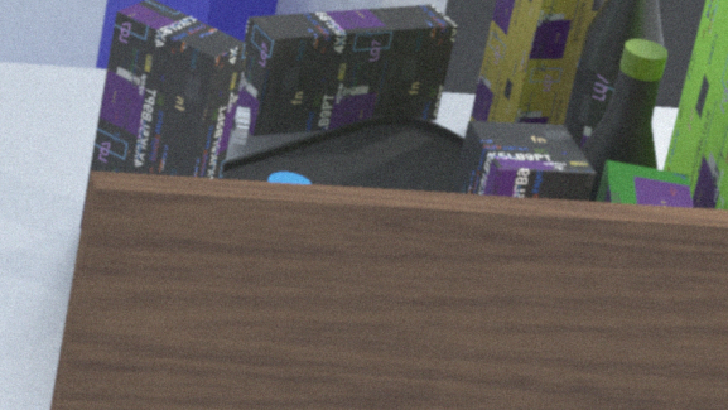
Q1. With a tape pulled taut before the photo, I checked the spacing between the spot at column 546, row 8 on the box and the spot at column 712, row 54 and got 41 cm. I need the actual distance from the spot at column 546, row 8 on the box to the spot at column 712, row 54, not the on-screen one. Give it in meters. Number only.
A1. 0.41

